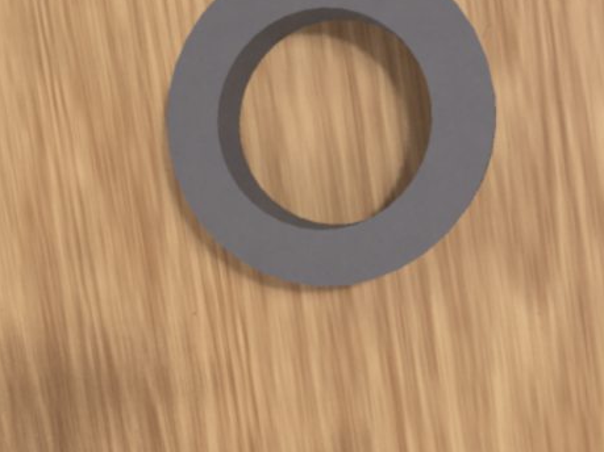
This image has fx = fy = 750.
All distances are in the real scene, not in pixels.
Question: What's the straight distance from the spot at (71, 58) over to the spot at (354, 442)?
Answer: 194 millimetres.

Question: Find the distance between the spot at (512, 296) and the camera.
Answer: 273 millimetres.

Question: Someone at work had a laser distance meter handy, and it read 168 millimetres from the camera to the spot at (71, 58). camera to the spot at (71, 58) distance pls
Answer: 168 millimetres.

